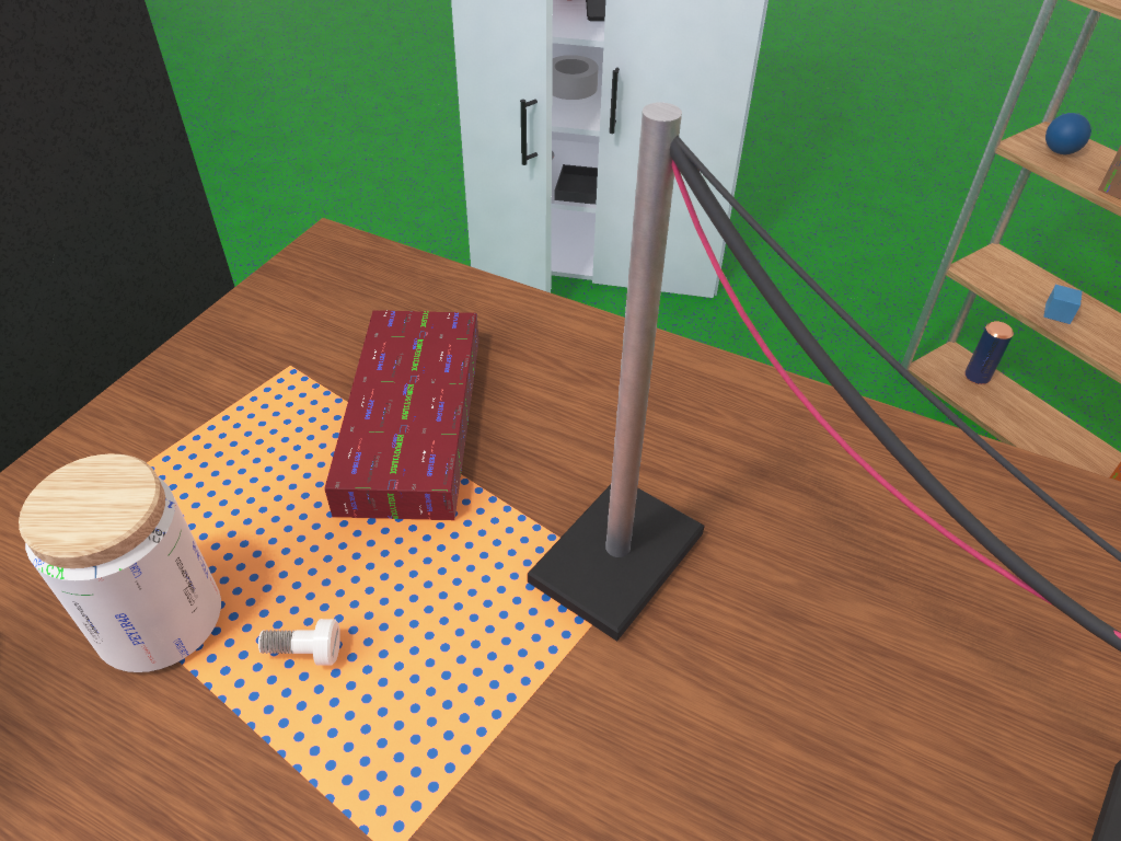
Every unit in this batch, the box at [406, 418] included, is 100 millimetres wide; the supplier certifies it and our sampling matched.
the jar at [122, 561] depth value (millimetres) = 518
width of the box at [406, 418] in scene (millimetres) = 100
